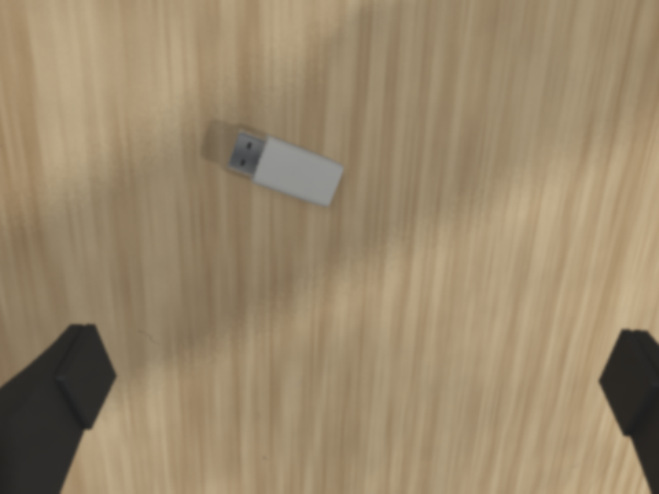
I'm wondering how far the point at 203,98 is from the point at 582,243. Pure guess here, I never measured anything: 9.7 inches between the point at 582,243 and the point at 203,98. ~8.4 inches
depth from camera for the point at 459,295 Maybe 10.6 inches.
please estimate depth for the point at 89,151 Estimated at 7.9 inches.
